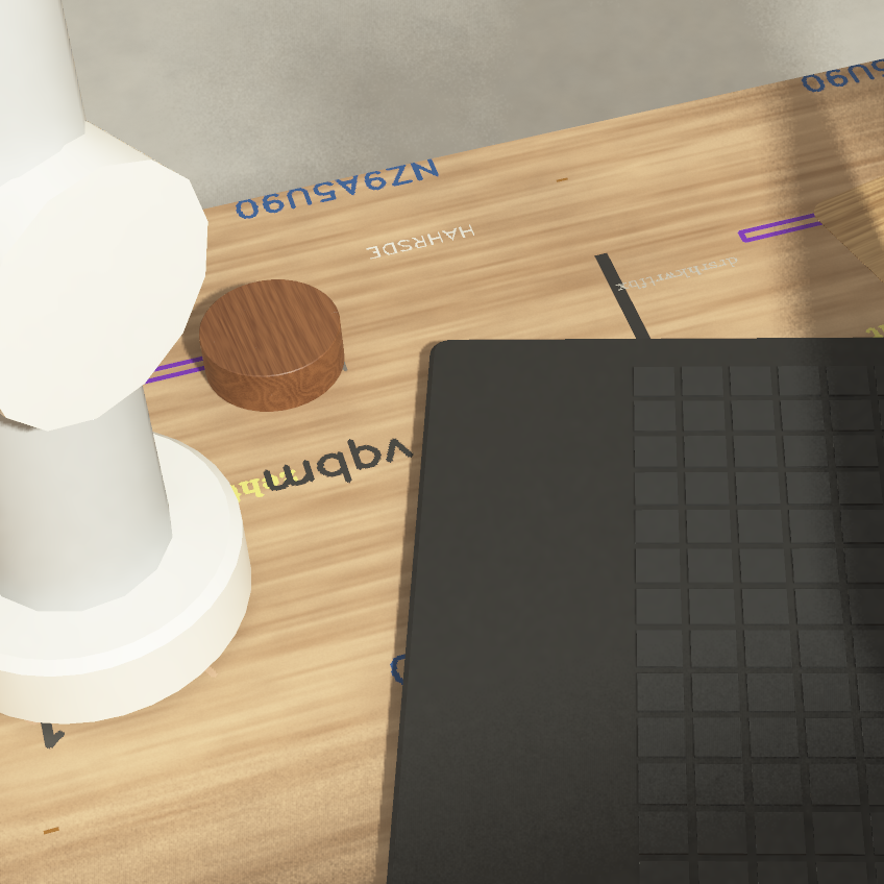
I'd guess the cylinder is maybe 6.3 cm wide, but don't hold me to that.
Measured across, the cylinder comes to 5.5 cm.
